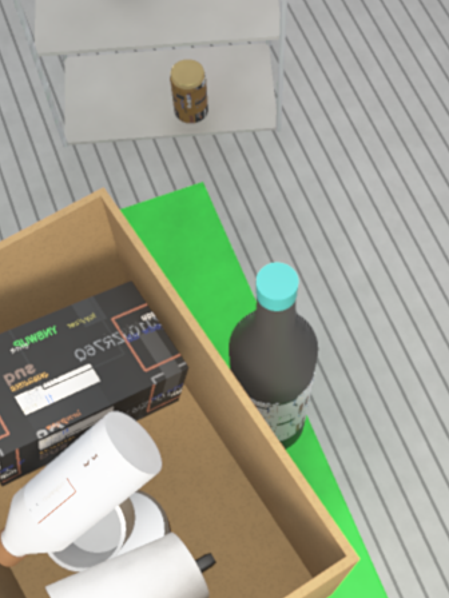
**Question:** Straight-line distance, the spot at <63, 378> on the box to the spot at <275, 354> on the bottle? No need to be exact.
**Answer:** 18 cm

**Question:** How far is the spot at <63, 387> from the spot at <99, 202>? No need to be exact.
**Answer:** 17 cm

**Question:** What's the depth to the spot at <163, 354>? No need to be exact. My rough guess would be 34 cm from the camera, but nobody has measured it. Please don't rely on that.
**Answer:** 69 cm

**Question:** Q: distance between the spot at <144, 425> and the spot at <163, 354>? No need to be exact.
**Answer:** 17 cm

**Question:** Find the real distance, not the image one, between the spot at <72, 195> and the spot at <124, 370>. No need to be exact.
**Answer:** 134 cm

